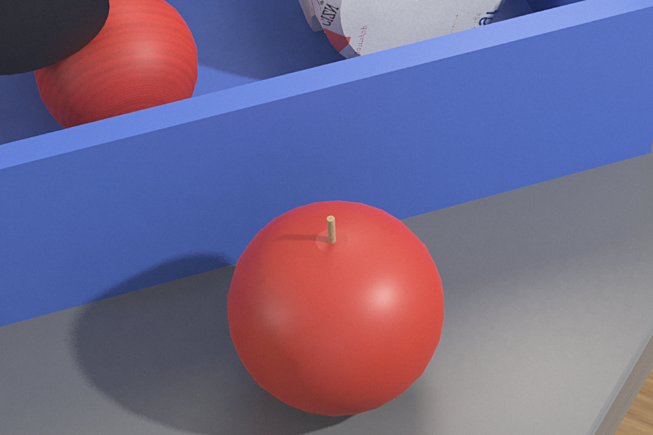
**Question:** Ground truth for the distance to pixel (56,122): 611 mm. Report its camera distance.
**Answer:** 611 mm

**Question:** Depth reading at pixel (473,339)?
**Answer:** 538 mm

